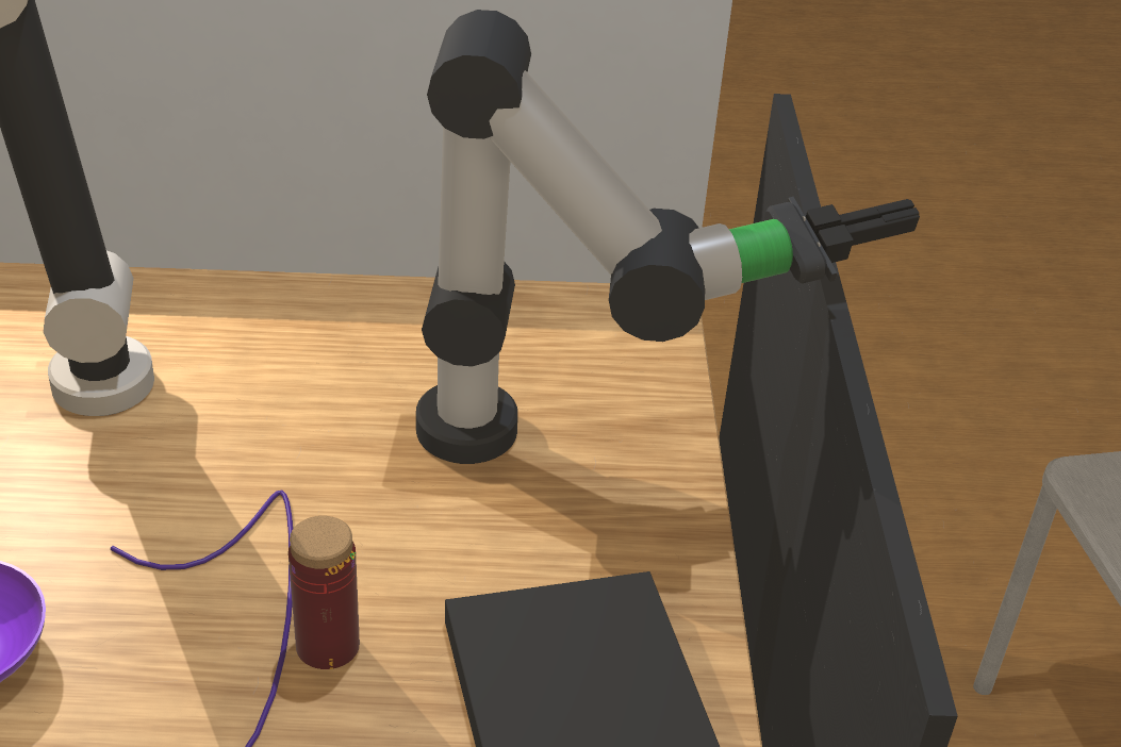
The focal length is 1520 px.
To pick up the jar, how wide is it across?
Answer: 0.06 m
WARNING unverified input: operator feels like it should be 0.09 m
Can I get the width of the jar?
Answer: 0.06 m
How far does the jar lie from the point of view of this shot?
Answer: 1.38 m
